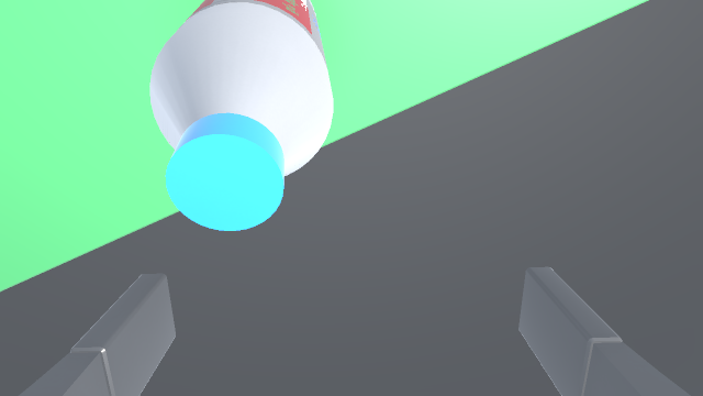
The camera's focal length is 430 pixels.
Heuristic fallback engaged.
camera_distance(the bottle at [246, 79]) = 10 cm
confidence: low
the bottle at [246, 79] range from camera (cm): 13
